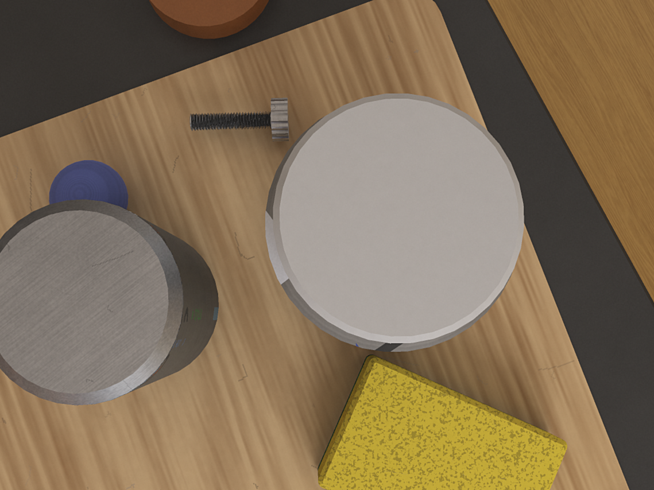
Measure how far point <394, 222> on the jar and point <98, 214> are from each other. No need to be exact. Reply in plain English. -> My estimate is 0.1 m.
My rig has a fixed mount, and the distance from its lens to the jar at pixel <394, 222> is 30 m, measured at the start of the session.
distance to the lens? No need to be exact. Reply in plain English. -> Roughly 0.27 m. The 30 m figure must have the wrong number or unit.
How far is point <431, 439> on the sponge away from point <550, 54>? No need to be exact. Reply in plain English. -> Around 1.06 m, point to point.
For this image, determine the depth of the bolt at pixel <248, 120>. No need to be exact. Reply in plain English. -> I'd estimate 0.42 m.
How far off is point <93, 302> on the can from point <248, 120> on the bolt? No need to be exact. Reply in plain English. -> My estimate is 0.14 m.
